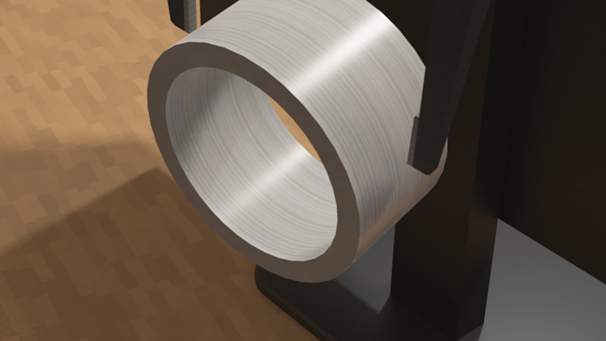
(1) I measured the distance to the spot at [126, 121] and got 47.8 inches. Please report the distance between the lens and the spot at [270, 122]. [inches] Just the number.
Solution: 23.5
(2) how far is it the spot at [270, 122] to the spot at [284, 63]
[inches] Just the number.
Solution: 4.8
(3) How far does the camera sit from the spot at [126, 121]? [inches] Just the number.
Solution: 47.8
